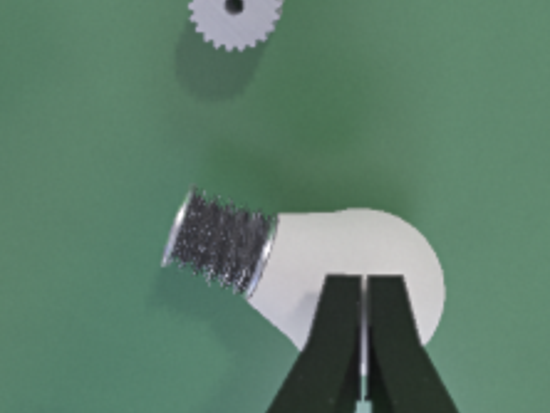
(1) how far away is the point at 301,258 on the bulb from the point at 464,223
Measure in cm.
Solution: Roughly 6.4 cm in a straight line.
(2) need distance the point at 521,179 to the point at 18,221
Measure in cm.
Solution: My estimate is 17 cm.
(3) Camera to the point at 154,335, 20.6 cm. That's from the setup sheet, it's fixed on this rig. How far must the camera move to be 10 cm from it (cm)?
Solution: It works out to 10.6 cm.
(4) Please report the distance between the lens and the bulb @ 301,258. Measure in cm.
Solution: It's 14.7 cm away.
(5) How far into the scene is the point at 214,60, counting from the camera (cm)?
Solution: That's 16.3 cm.
